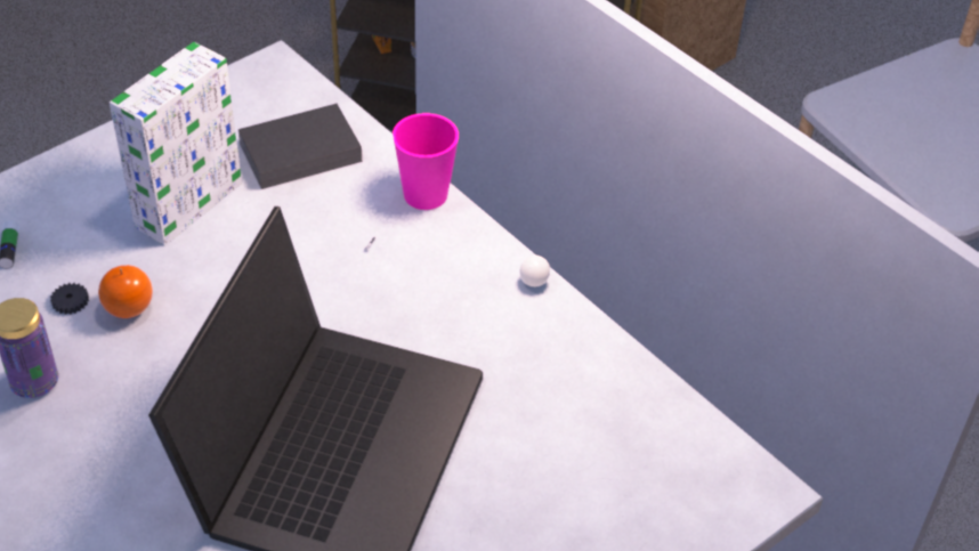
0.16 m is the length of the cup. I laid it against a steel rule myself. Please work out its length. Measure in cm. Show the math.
True size = 16.0 cm, as given
Answer: 16.0 cm
